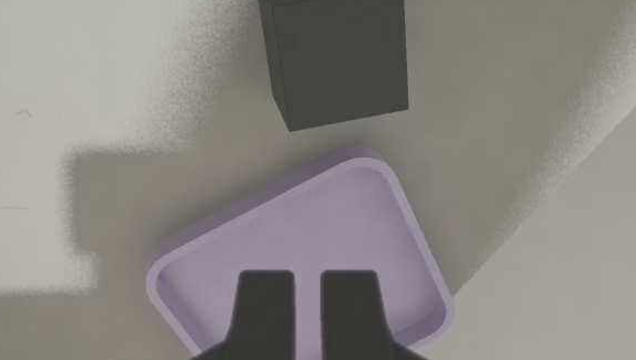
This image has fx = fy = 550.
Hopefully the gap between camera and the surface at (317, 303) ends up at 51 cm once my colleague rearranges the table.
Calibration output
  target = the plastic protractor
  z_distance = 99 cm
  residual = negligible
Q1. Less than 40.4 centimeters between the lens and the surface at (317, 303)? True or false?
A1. true

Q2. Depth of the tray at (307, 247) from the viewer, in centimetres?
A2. 24.8

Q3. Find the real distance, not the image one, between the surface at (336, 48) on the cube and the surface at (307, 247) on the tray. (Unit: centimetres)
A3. 10.4

